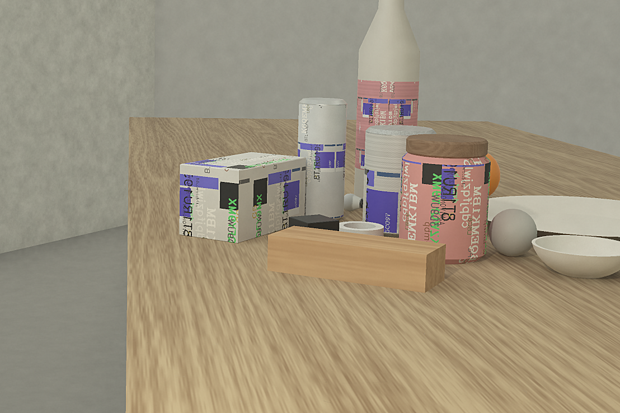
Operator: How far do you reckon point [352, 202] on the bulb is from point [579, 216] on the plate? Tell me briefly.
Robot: Close to 26.3 centimetres.
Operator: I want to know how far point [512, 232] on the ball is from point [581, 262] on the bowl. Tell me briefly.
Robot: Just about 9.4 centimetres.
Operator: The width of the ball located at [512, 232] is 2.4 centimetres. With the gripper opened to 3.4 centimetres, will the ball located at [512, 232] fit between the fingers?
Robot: yes
